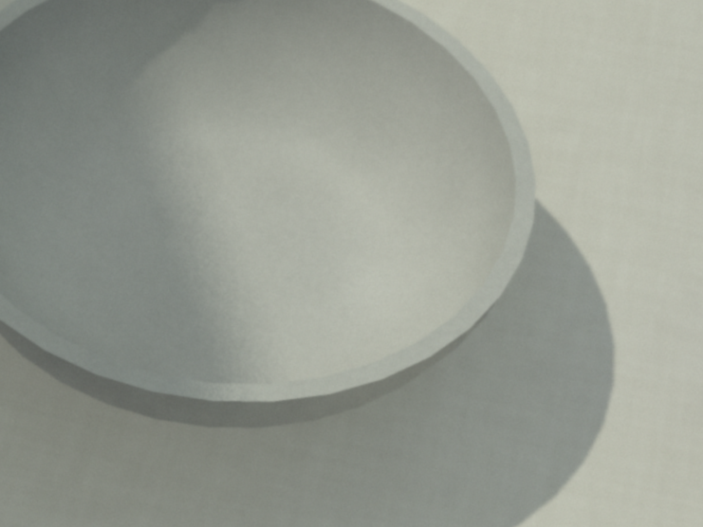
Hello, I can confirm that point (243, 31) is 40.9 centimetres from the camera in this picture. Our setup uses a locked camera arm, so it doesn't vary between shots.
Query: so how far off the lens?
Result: According to the information above, 40.9 centimetres.
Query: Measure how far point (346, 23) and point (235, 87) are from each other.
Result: It comes to 2.5 centimetres.
